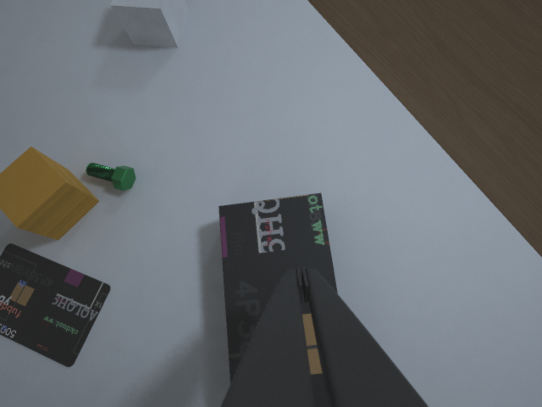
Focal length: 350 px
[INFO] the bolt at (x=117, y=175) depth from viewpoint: 23.9 cm
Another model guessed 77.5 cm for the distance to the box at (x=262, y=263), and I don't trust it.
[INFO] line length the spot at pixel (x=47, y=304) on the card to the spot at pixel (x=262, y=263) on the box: 14.9 cm
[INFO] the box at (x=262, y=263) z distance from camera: 20.2 cm
